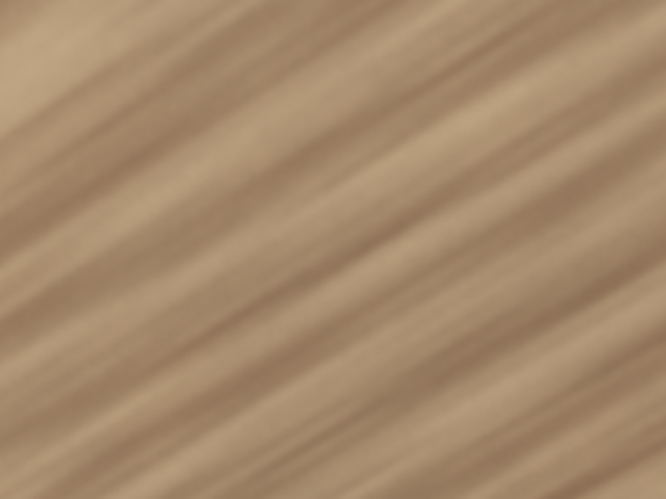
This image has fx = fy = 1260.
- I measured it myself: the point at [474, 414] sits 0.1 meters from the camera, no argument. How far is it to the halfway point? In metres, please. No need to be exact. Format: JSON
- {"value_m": 0.05}
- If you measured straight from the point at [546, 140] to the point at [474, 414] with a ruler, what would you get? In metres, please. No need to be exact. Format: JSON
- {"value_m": 0.02}
